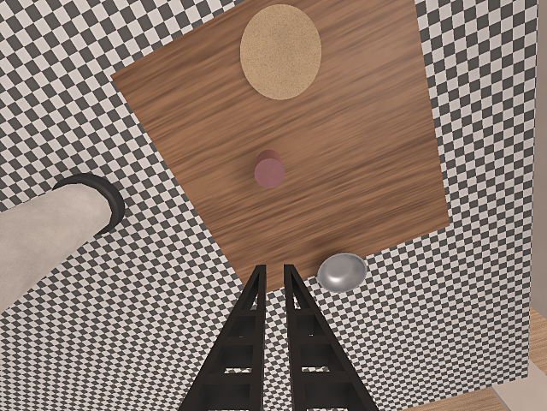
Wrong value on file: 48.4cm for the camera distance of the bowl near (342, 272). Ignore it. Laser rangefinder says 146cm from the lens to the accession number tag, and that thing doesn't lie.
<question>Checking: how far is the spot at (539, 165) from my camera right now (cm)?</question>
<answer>50.4cm</answer>
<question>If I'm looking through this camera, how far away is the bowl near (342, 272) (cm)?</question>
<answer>41.3cm</answer>
